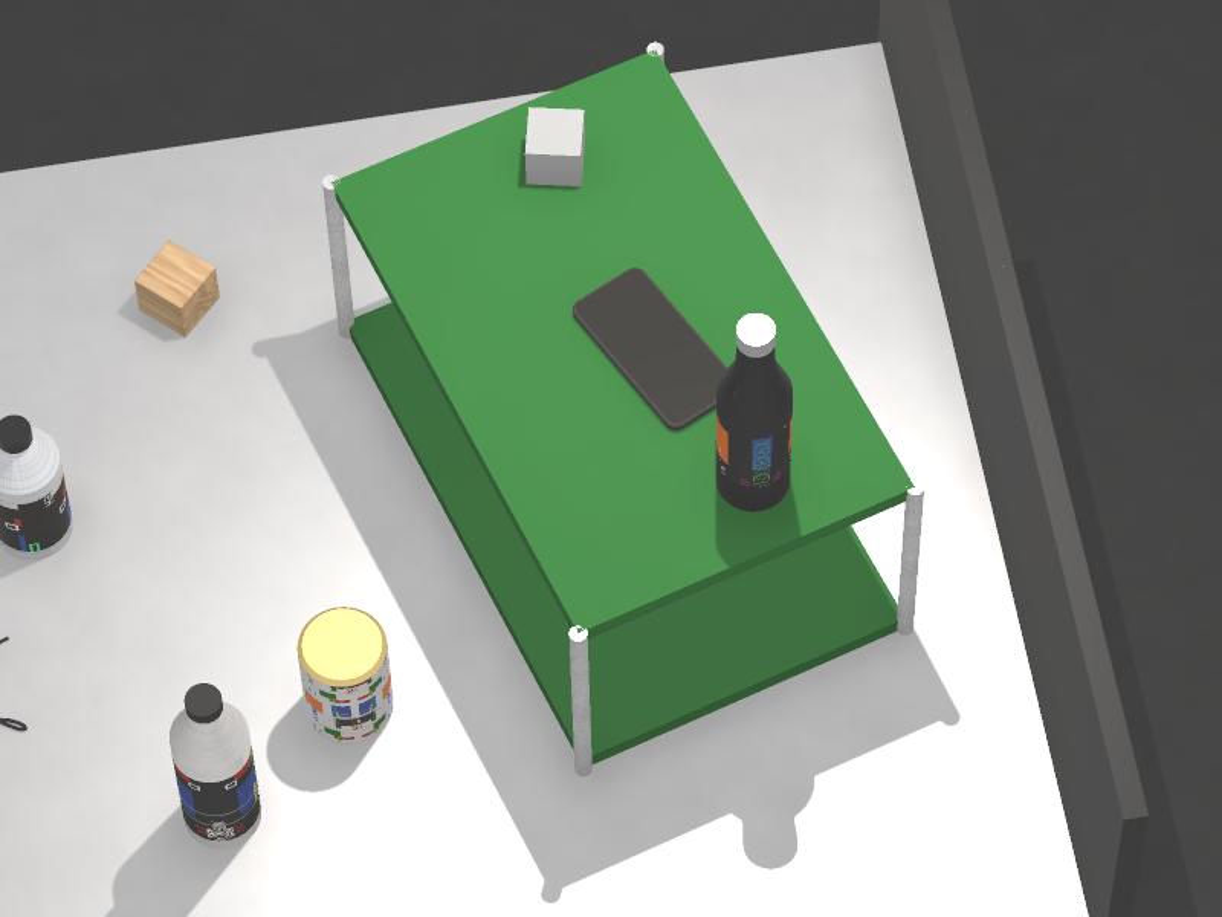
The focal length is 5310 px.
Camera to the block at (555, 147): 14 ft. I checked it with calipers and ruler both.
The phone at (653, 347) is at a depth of 14 ft.
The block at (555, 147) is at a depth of 14 ft.
